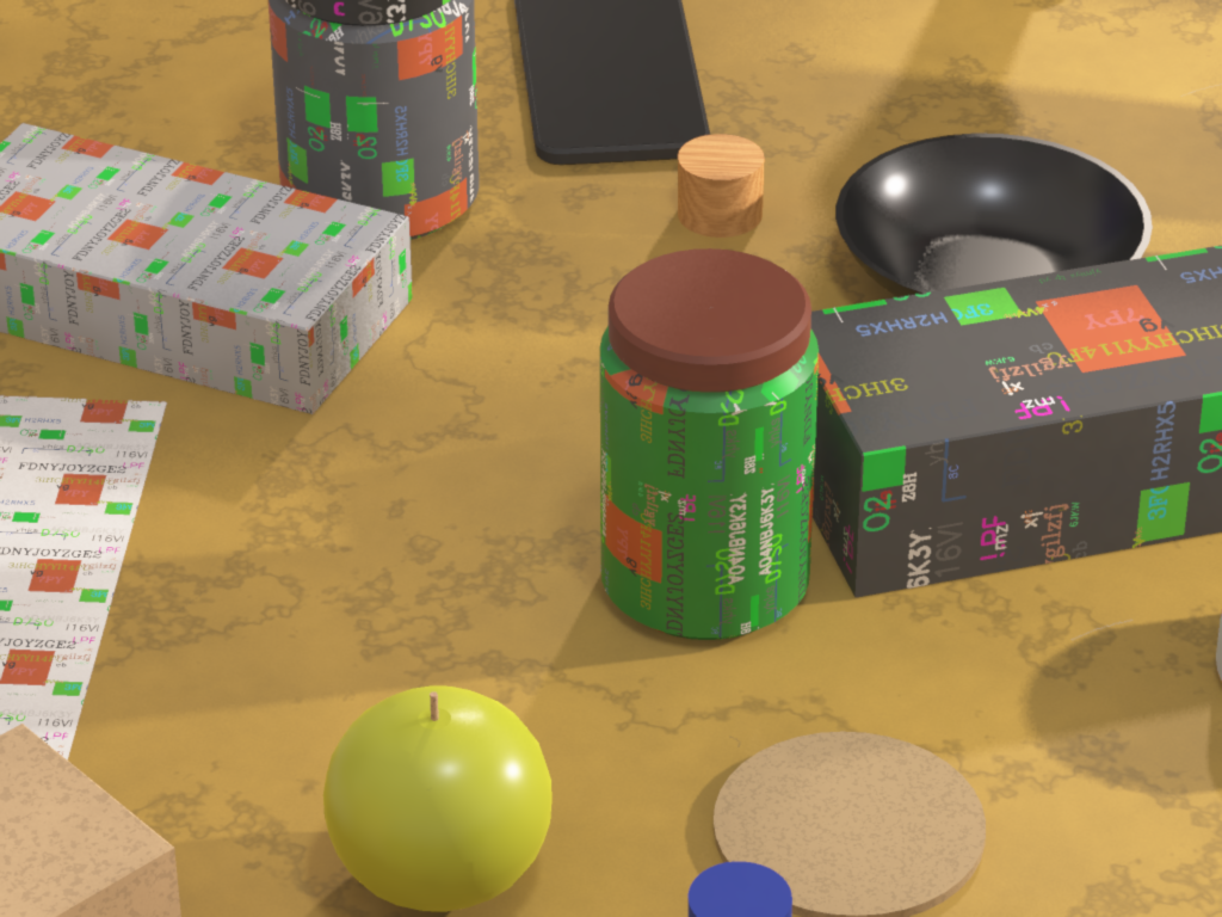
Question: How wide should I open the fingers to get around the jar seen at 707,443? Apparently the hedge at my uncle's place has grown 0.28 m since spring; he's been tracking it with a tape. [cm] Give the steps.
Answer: Distance from the camera ≈ 130.2 cm
Endpoints: (600, 444), (814, 444)
Apparent size = 814 - 600 = 214 px
Focal length ≈ 3710 px
Actual size = distance from the camera × apparent size / focal length = 130.2 × 214 / 3710 = 7.5 cm
